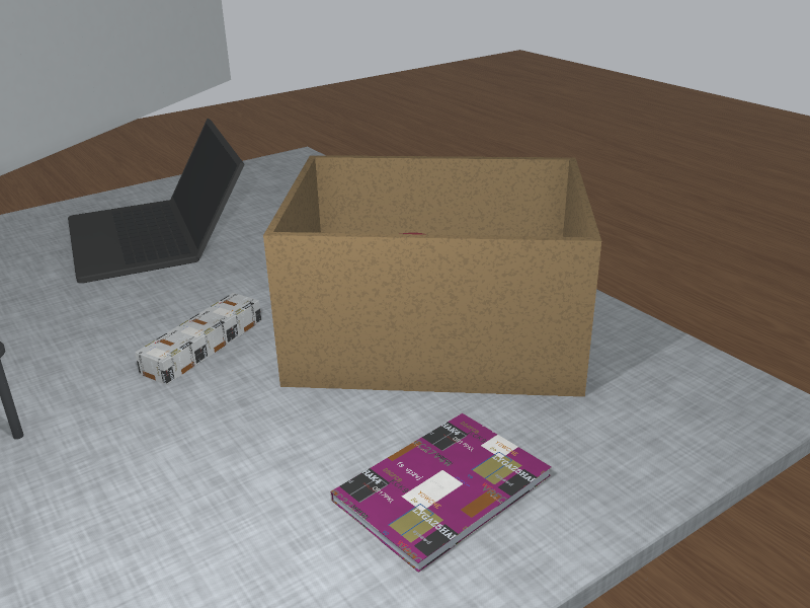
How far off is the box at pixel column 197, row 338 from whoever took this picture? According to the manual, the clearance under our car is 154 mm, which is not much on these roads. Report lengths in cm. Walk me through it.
Real size ≈ 20.3 cm
Edge pixels: (141, 374), (258, 302)
Apparent size = √((258 − 141)² + (374 − 302)²) = 137 px
Focal length ≈ 800 px
Depth = focal length × real size ÷ apparent size = 800 × 20.3 ÷ 137 = 118.5 cm
